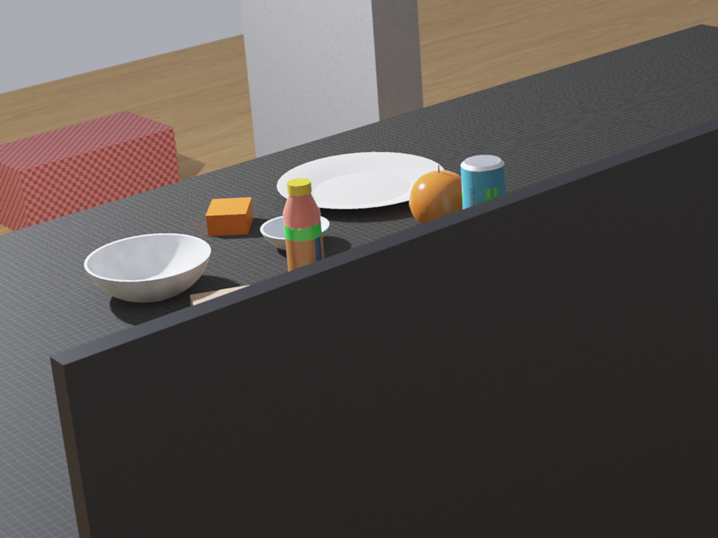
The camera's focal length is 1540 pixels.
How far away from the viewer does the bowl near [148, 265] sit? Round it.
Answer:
~2 m
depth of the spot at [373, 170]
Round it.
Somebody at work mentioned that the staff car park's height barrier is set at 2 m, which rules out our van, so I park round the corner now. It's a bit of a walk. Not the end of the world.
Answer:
~2.3 m
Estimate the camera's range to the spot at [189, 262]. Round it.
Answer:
~1.9 m
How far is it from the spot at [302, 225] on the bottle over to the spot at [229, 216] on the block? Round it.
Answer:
~0.2 m
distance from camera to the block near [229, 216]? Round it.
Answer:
~2.1 m
